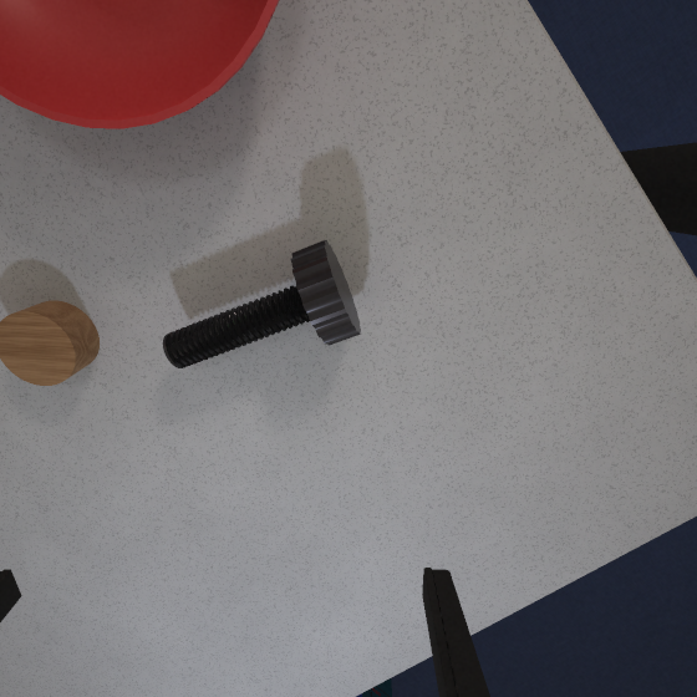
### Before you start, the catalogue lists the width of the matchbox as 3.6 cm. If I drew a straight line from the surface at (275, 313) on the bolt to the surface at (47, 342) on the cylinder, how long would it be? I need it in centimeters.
12.4 cm

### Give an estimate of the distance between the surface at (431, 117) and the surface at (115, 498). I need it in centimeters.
29.9 cm

